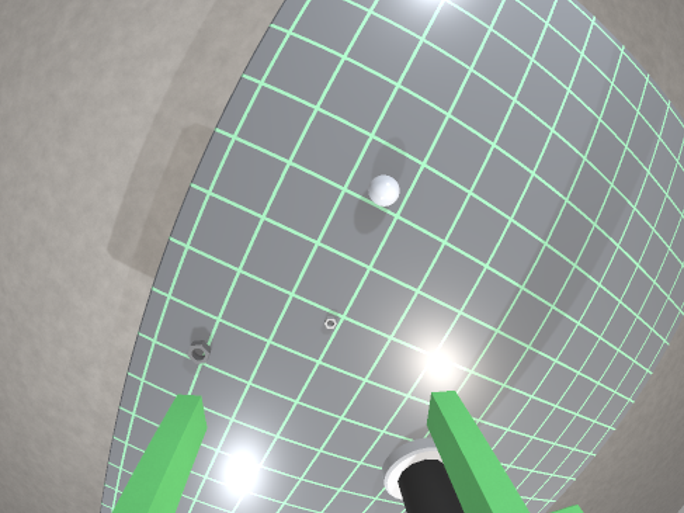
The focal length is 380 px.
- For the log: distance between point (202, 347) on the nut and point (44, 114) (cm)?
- 120.8 cm
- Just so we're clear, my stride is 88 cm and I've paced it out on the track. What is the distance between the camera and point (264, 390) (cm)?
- 34.7 cm
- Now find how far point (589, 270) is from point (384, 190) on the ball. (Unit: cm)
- 25.8 cm
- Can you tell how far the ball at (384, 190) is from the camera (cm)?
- 29 cm
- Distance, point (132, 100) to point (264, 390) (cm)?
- 104.3 cm
